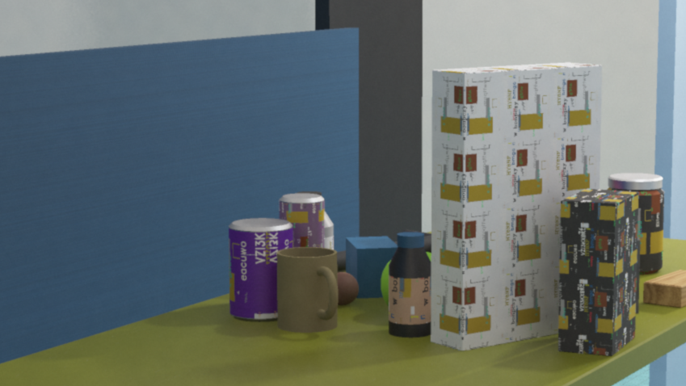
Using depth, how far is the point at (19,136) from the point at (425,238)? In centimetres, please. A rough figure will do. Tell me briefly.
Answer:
Roughly 60 centimetres.
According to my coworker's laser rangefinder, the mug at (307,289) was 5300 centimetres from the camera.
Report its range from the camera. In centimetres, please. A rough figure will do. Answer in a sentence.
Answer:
About 192 centimetres, going by the photo. Is 5300 centimetres a typo?
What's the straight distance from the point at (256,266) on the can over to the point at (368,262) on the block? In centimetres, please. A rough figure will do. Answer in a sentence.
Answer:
My estimate is 19 centimetres.
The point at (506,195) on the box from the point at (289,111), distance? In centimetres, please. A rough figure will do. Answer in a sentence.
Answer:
I get 82 centimetres.
